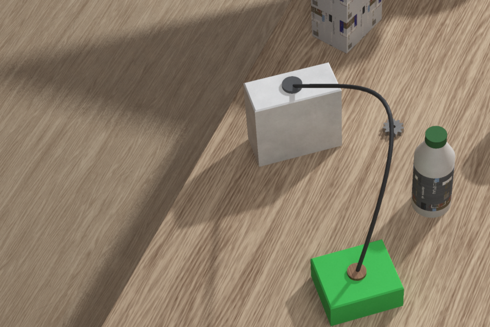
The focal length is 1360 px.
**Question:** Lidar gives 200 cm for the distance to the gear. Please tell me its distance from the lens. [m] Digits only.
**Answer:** 2

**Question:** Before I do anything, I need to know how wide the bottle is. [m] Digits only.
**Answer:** 0.05

